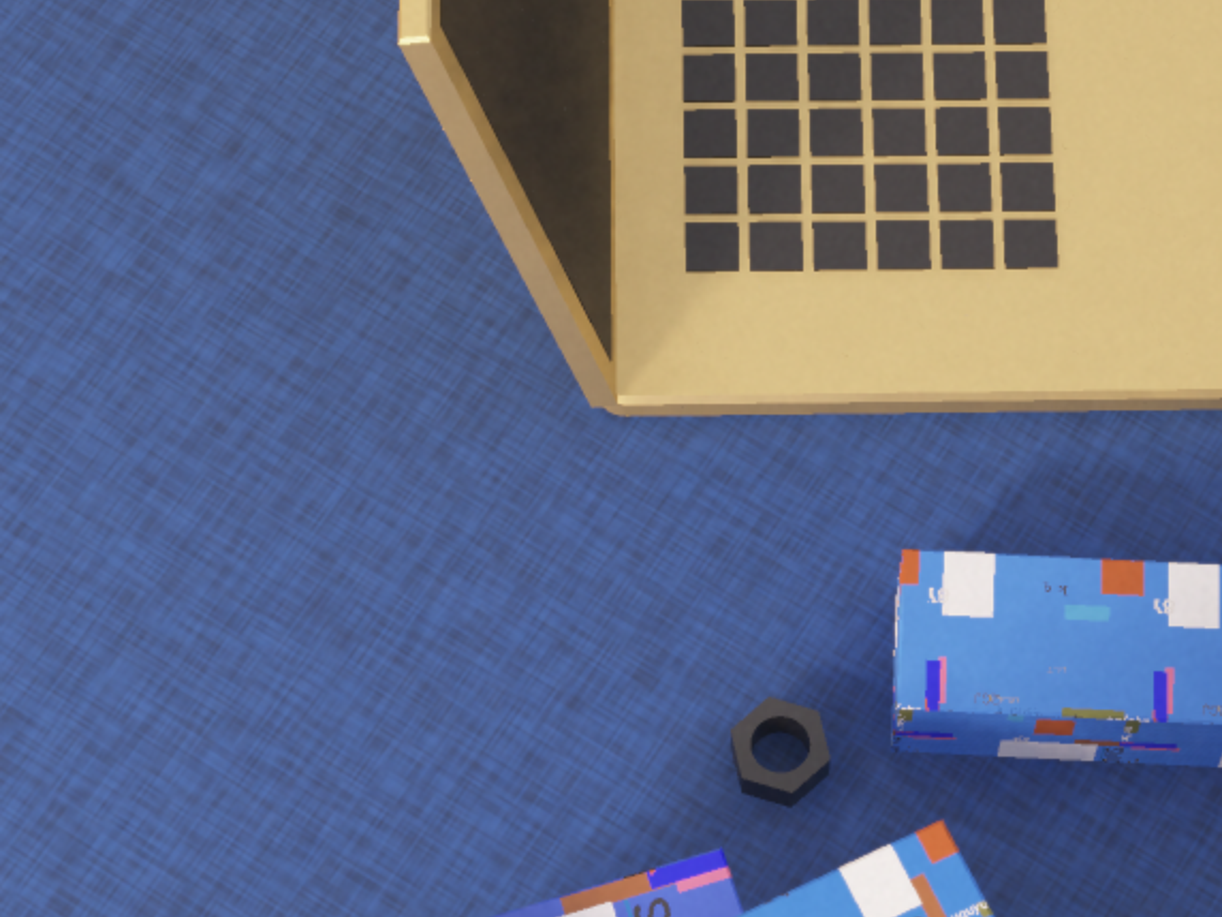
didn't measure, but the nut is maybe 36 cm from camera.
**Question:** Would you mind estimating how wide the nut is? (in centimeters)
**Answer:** Something like 2.6 cm.

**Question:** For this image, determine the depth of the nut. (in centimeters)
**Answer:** About 105.1 cm.

